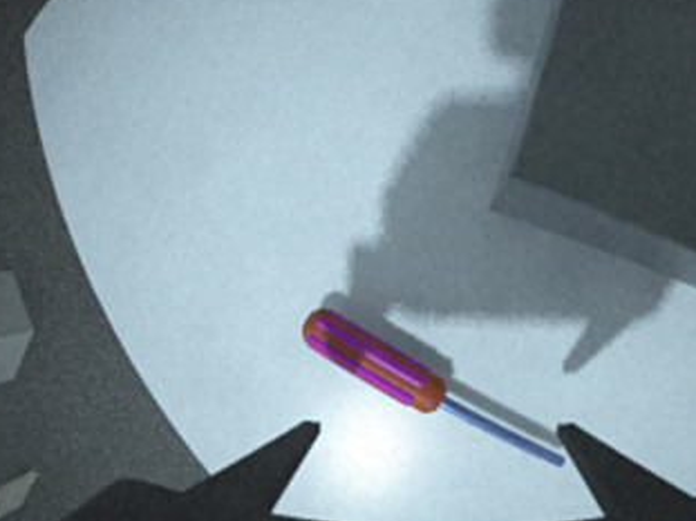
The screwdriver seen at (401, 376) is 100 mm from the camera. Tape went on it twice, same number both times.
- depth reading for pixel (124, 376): 965 mm
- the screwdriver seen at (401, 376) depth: 100 mm
